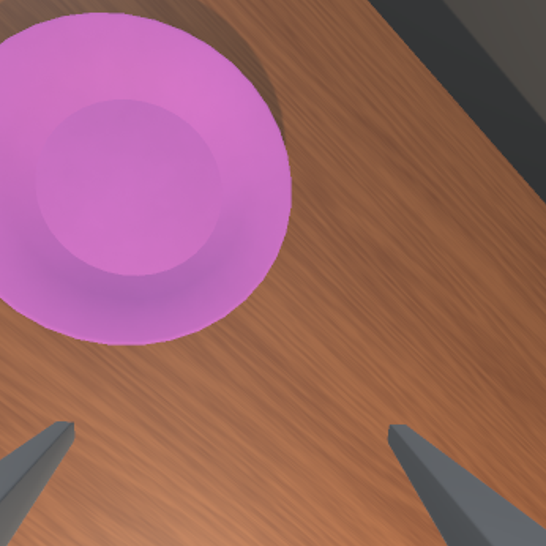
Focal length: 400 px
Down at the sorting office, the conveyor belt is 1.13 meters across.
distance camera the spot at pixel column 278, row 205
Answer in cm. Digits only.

28.8

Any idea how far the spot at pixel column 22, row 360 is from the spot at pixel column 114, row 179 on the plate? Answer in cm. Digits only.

13.5

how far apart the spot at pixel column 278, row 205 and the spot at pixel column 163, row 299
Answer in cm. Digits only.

10.4

